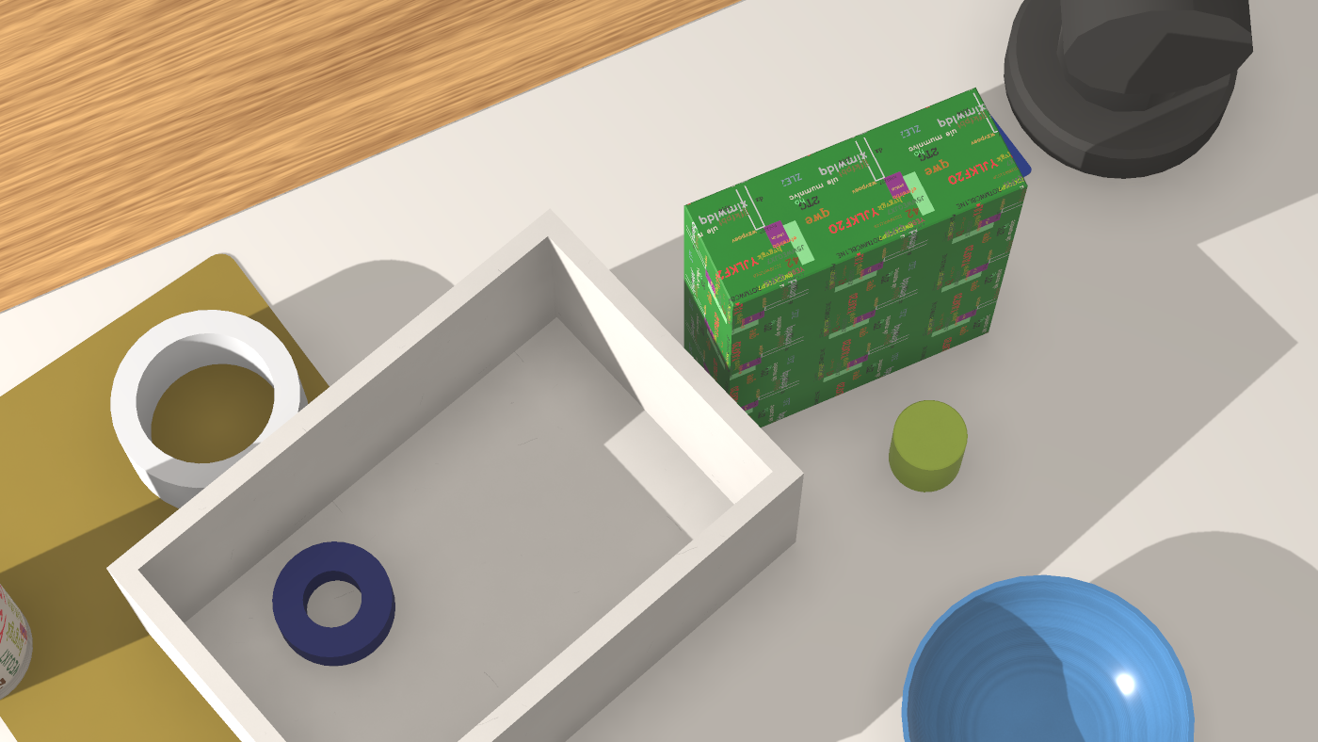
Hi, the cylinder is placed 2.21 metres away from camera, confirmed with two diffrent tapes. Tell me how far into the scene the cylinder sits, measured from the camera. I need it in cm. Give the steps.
Distance = 221.0 cm, as given
Answer: 221.0 cm
